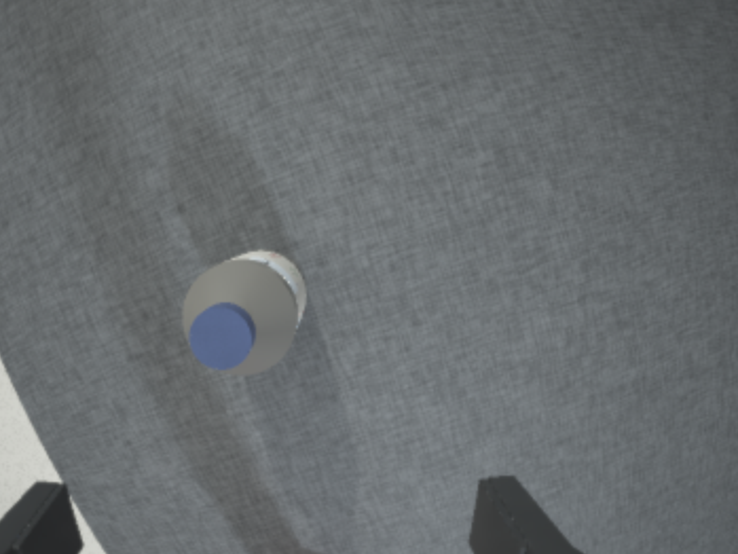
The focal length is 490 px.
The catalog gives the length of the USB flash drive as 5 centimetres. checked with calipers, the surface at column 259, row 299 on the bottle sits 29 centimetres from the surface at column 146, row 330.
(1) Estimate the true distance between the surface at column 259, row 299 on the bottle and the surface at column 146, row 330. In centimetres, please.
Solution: 29 centimetres
